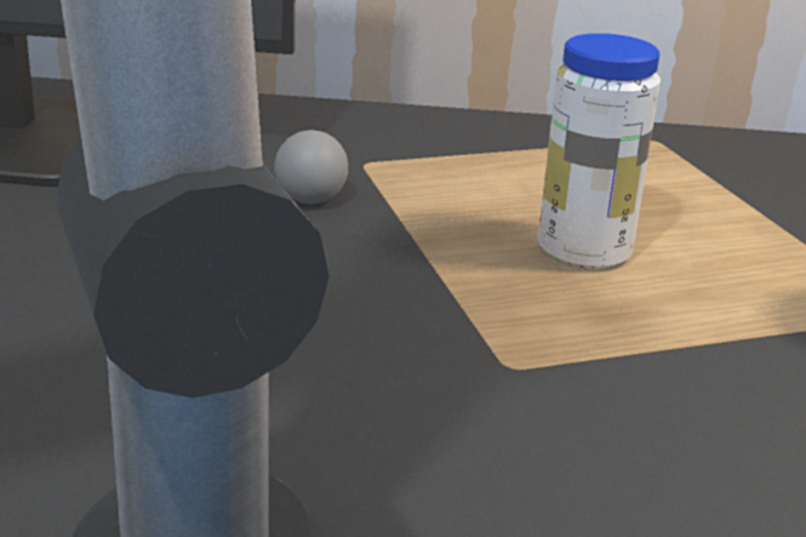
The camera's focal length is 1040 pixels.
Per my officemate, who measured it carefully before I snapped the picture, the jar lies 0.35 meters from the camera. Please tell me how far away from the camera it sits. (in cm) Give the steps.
Distance = 35.0 cm (from the question)
There's nothing to calculate: the depth is 35.0 cm.
